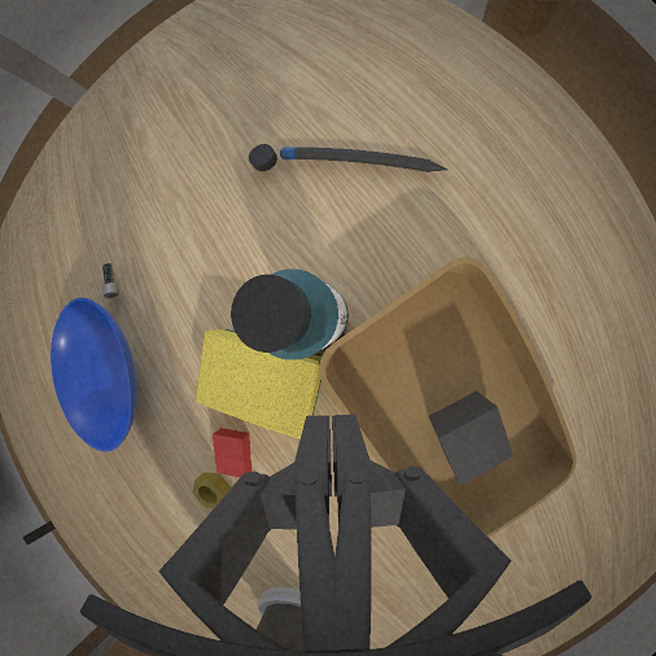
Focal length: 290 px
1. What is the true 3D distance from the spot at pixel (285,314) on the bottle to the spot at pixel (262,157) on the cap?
17 cm
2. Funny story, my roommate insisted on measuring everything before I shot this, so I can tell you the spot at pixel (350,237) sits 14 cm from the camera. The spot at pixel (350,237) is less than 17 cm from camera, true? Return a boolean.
True
